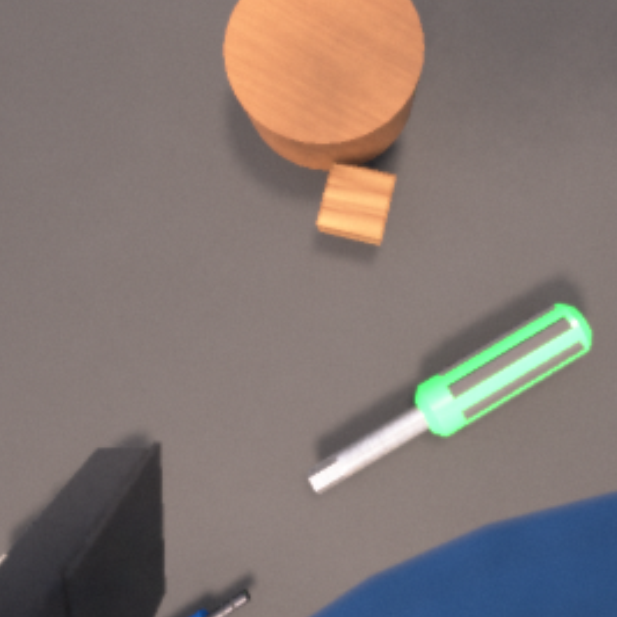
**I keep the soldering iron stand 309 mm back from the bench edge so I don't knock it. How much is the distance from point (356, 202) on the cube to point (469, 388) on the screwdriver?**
About 64 mm

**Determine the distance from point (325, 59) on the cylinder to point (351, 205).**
About 44 mm

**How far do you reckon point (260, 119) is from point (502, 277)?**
About 93 mm

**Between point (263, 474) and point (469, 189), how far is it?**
About 112 mm

